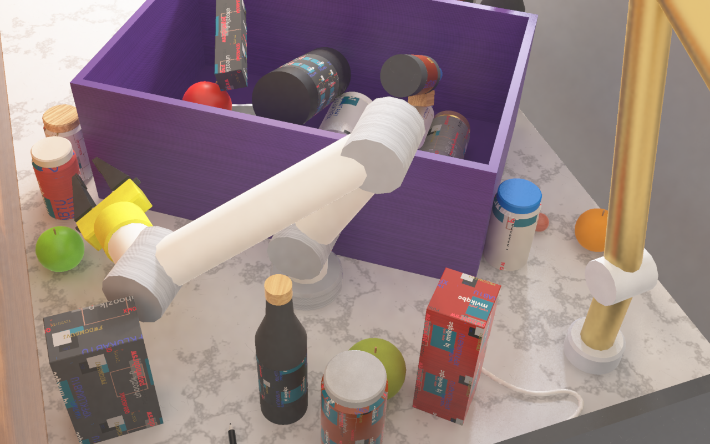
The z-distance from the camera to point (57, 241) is 1167 mm.
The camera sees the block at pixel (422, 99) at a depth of 1322 mm.
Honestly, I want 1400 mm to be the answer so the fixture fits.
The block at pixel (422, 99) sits 1322 mm from the camera.
